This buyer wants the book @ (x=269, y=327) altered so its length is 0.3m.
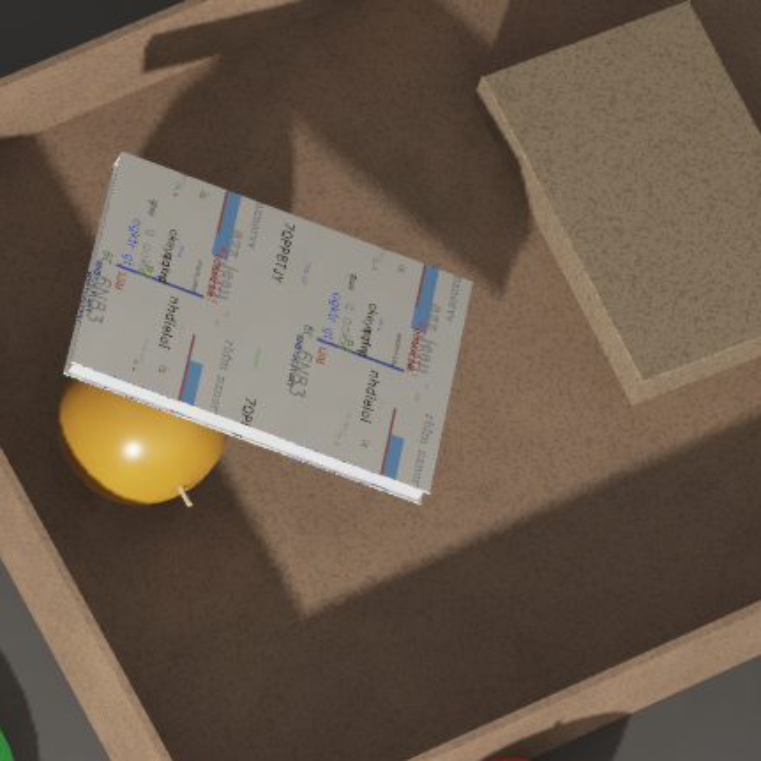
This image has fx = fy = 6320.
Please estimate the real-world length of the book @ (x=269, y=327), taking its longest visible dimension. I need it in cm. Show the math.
Depth ≈ 301.4 cm
Edge pixels: (91, 261), (449, 393)
Apparent size = √((449 - 91)² + (393 - 261)²) = 382 px
Actual size = depth · apparent size / focal length = 301.4 · 382 / 6320 = 18.2 cm
